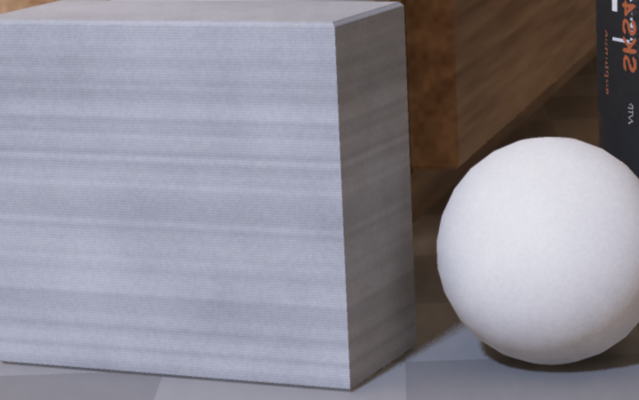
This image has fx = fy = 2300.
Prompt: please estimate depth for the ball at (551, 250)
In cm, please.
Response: ~41.3 cm.

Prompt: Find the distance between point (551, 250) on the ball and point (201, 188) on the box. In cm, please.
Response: ~6.6 cm.

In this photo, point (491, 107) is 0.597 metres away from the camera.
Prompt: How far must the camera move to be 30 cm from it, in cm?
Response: 29.7 cm.

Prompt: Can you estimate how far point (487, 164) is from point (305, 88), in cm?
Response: ~3.8 cm.

